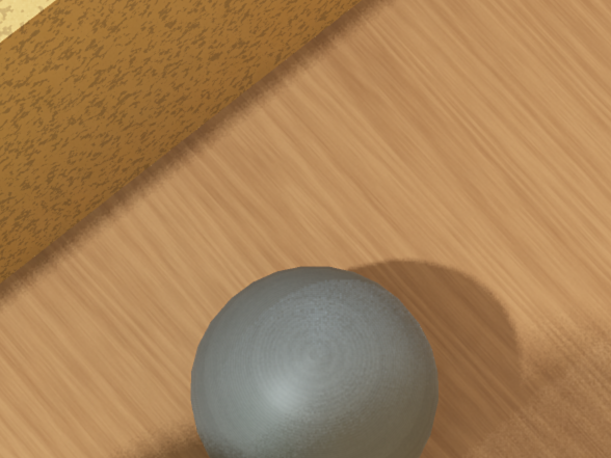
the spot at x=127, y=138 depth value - 59.1 cm.
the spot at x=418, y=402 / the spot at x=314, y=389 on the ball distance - 2.6 cm.
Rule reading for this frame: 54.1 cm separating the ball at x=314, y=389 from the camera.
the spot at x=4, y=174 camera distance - 55.5 cm.
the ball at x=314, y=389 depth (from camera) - 54.1 cm.
